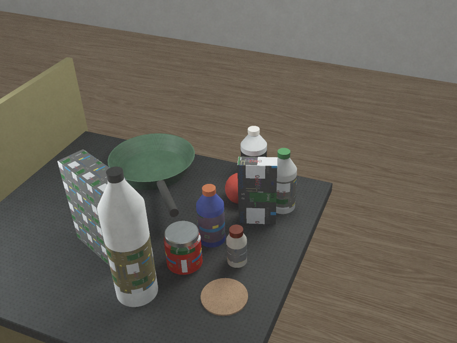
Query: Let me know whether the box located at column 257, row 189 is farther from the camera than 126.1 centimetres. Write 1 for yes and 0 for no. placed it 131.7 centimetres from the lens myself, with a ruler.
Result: 1
